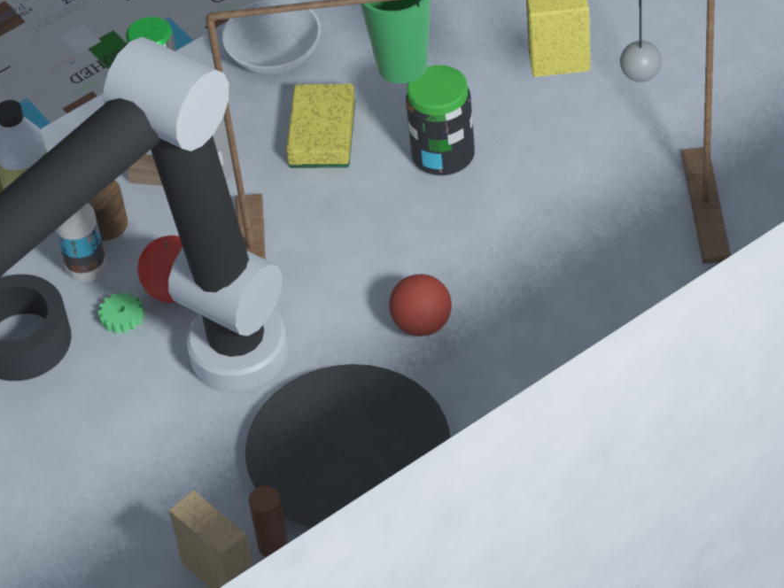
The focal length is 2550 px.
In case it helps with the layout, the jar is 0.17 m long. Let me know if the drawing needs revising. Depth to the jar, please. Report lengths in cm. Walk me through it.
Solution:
Physical size ≈ 17.0 cm, as given
Endpoints: (435, 66), (444, 174)
Size in pixels = √((444 - 435)² + (174 - 66)²) = 108 px
Distance = focal length · physical size / size in pixels = 2550 · 17.0 / 108 = 401.4 cm
